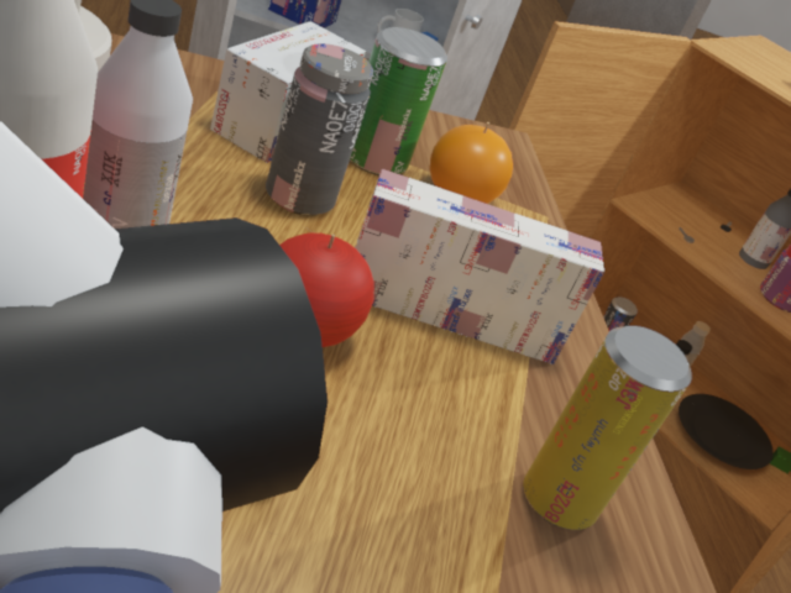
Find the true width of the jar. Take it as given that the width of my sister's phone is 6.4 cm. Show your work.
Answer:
Depth ≈ 73.5 cm
Edge pixels: (282, 120), (355, 140)
Size in the image = √((355 - 282)² + (140 - 120)²) = 76 px
Focal length ≈ 920 px
Actual size = depth · size in the image / focal length = 73.5 · 76 / 920 = 6.1 cm
